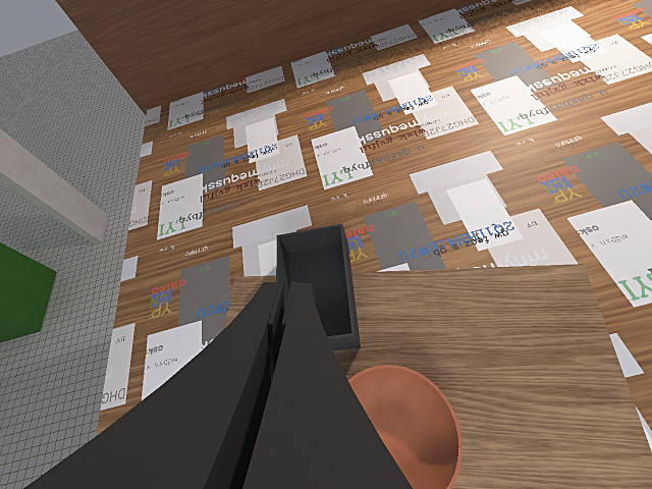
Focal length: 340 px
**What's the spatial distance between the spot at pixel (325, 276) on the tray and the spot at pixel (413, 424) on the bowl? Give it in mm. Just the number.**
199

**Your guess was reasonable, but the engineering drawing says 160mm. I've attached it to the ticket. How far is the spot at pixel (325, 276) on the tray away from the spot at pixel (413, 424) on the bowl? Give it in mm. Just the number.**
160

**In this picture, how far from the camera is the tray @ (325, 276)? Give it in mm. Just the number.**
369

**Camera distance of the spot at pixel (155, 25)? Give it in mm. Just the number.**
524

